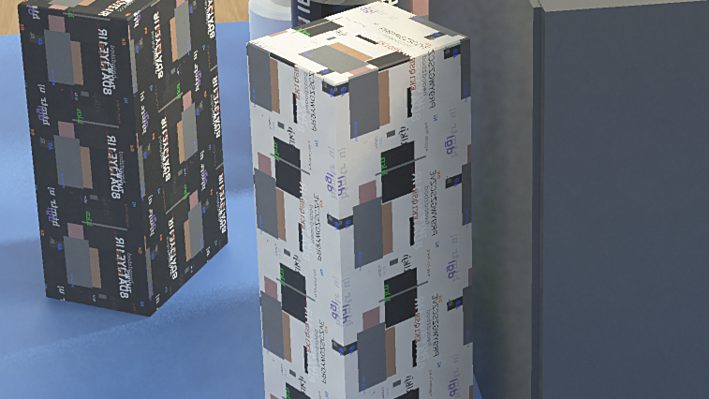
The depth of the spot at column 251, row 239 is 51 in.
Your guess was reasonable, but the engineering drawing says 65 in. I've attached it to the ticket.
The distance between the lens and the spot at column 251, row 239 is 65 in.
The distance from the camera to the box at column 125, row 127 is 59 in.
